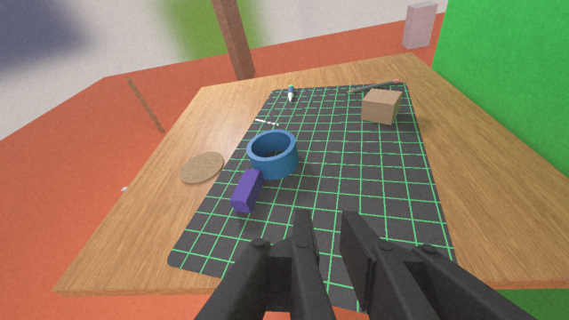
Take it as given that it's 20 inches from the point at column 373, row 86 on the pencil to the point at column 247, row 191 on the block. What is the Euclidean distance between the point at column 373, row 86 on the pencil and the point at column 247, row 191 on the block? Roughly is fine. Using the given value, 20 inches.
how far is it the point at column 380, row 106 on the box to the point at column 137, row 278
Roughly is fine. It comes to 23 inches.
